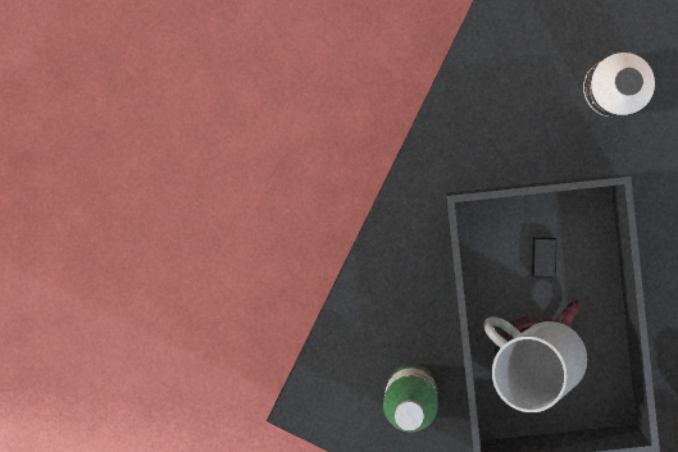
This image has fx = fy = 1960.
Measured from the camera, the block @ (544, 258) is 225cm away.
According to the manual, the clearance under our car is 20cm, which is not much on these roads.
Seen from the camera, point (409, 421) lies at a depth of 206cm.
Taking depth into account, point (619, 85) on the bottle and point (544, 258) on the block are 27cm apart.
